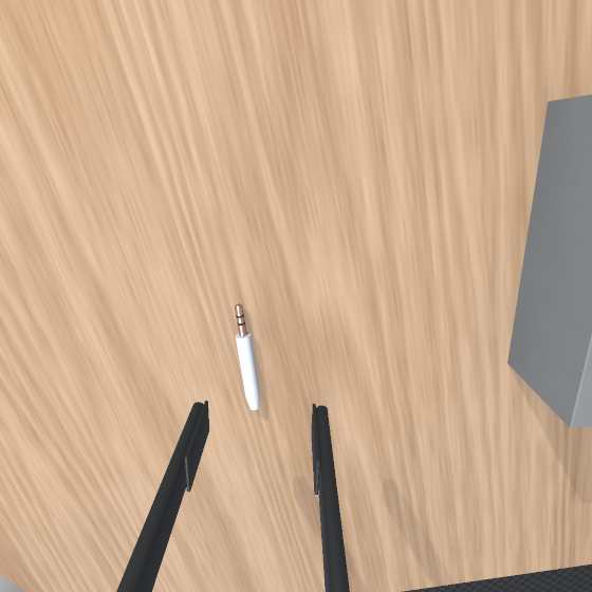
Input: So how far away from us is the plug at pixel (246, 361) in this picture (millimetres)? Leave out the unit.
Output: 173
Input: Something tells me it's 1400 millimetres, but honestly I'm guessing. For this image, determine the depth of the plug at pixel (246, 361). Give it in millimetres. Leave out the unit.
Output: 173
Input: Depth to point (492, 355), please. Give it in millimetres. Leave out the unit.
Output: 179
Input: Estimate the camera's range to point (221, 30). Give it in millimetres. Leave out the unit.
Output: 135
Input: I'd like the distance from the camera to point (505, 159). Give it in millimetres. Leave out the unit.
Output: 149
